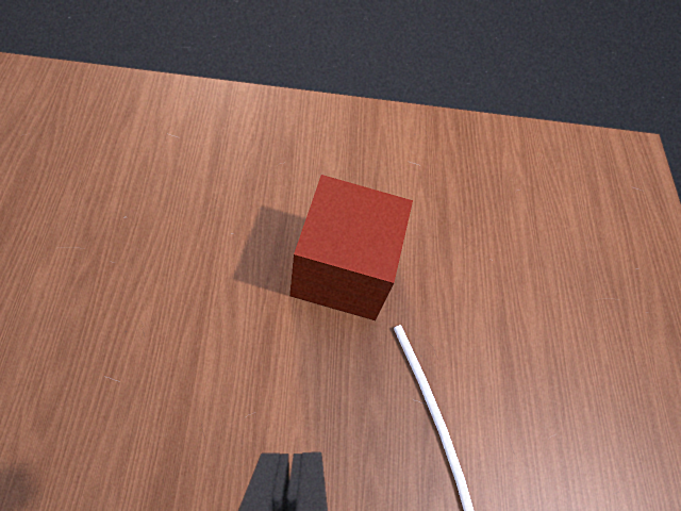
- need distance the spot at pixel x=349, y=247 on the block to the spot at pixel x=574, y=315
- About 16.7cm.
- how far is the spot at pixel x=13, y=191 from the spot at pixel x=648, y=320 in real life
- approx 42.6cm
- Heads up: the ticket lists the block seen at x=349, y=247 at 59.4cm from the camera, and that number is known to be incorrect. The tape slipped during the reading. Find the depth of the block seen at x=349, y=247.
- It's 29.3cm away.
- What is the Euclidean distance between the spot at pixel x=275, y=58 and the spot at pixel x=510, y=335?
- I get 134.1cm.
